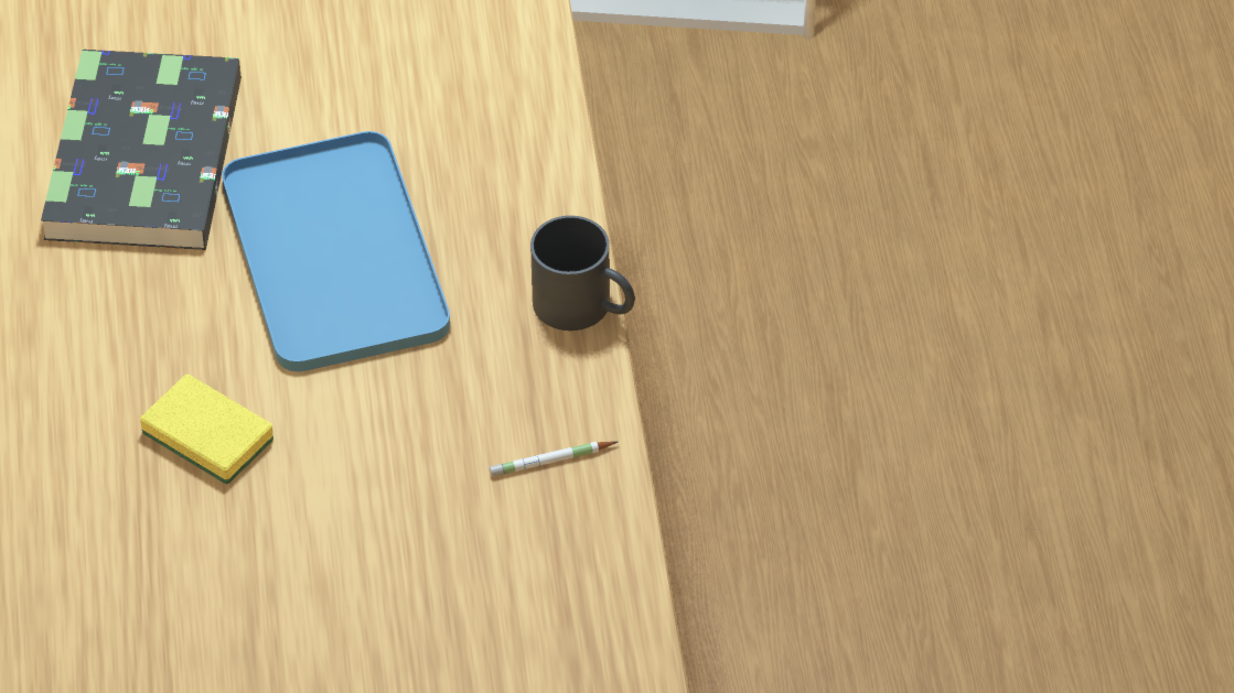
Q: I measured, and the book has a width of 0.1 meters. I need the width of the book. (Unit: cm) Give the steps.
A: True size = 10.0 cm (your figure)
No estimate is needed, so the answer is 10.0 cm.
